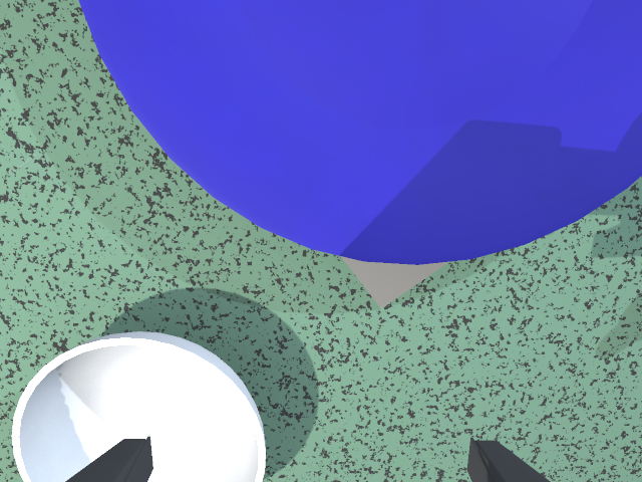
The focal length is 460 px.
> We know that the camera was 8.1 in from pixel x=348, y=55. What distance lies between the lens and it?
8.1 in
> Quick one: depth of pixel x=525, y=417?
10.2 in
